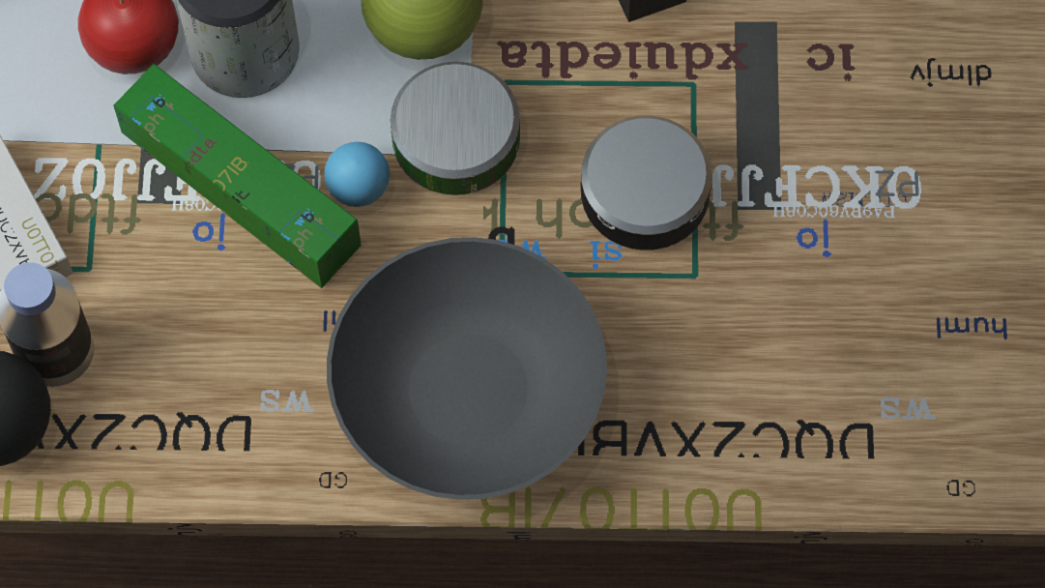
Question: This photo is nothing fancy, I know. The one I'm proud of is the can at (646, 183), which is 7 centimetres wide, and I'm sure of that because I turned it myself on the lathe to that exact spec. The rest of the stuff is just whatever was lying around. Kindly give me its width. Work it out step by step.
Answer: Physical size = 7.0 cm (your figure)
No estimate is needed, so the answer is 7.0 cm.
